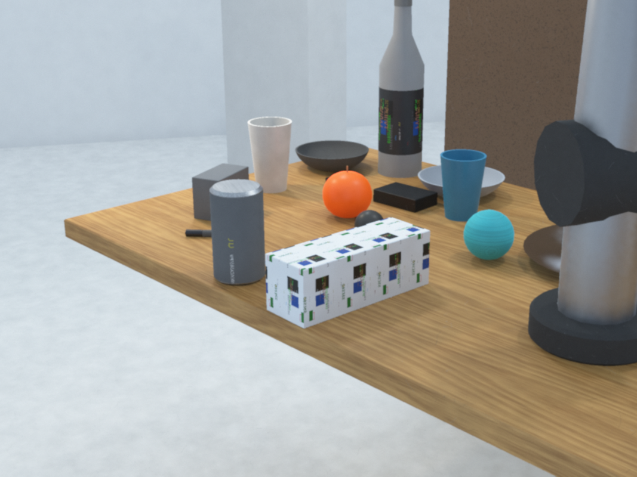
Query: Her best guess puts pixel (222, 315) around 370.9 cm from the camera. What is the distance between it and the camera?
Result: 273 cm
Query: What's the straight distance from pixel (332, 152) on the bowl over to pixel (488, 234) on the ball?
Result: 57.1 cm
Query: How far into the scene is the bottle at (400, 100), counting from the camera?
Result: 163.4 cm
